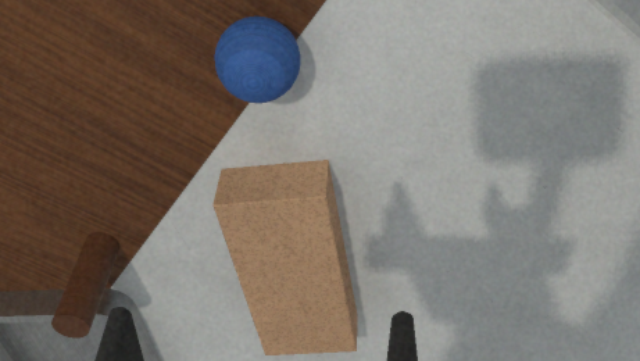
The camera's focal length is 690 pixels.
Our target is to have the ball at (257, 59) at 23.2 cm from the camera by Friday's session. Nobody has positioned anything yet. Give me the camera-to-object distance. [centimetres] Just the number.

30.4

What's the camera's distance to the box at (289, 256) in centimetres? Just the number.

39.5

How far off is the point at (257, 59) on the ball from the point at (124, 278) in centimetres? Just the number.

22.5

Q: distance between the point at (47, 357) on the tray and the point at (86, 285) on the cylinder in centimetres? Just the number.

15.8

